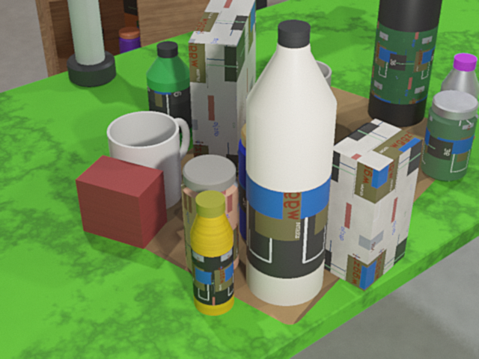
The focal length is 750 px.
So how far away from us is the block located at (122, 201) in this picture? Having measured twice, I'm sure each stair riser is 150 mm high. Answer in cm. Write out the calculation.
Physical size ≈ 11.4 cm
Edge pixels: (76, 189), (166, 213)
Size in the image = √((166 - 76)² + (213 - 189)²) = 93 px
Depth = focal length · physical size / size in the image = 750 · 11.4 / 93 = 91.9 cm
